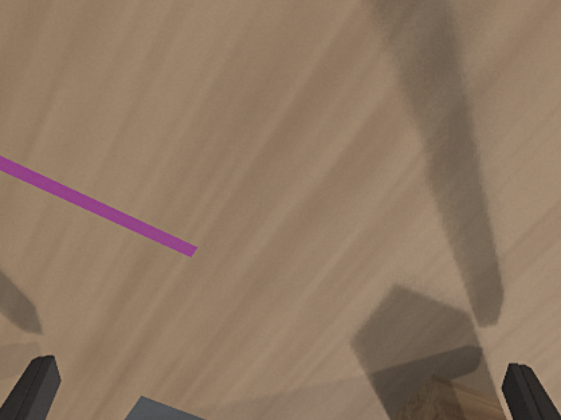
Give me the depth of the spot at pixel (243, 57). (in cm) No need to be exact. 10 cm.
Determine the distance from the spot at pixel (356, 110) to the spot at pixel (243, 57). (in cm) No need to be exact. 2 cm.
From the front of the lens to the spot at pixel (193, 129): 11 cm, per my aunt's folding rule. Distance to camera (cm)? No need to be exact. 11 cm.
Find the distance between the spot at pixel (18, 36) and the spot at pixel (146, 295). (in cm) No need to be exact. 6 cm.
